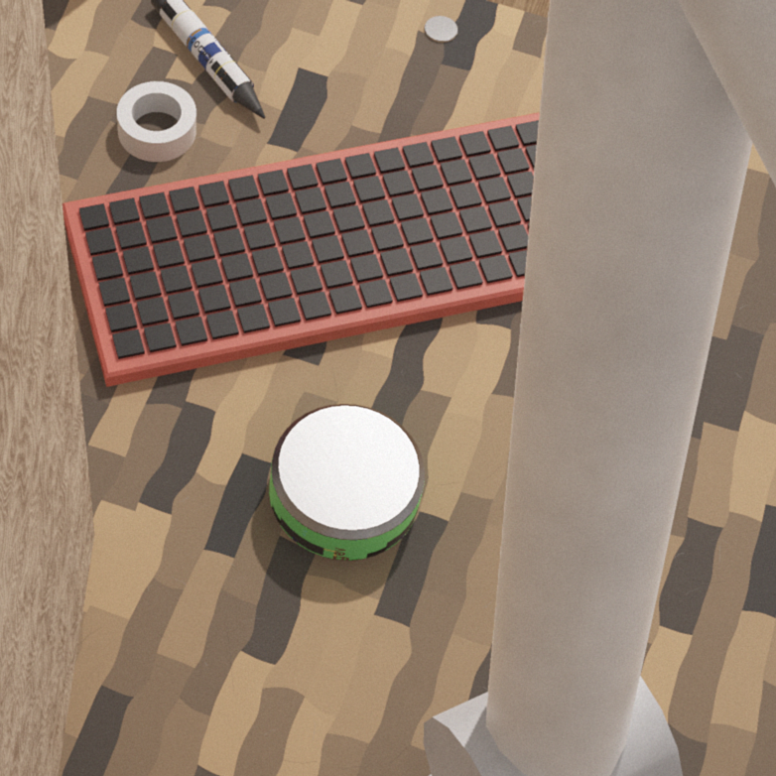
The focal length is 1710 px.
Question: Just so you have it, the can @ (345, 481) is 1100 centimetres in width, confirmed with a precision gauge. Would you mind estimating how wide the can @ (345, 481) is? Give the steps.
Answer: 1100 centimetres can't be right, so I'll go by the picture.
Depth ≈ 93.5 cm
Endpoints: (271, 467), (420, 497)
Size in the image = √((420 - 271)² + (497 - 467)²) = 152 px
Physical size = depth · size in the image / focal length = 93.5 · 152 / 1710 = 8.3 cm
